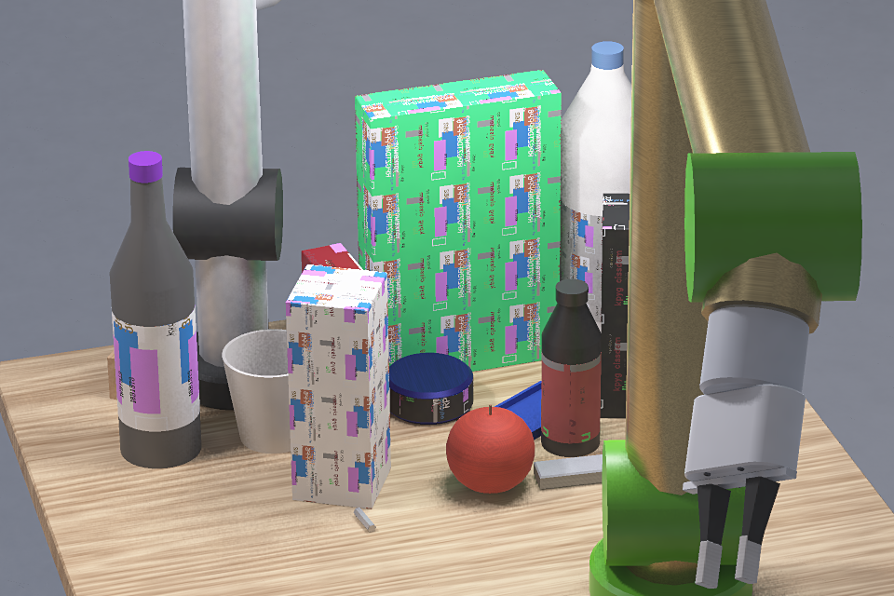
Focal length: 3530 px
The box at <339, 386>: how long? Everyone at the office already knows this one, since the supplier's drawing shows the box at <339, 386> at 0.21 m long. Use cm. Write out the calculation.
True size = 21.0 cm (your figure)
No estimate is needed, so the answer is 21.0 cm.
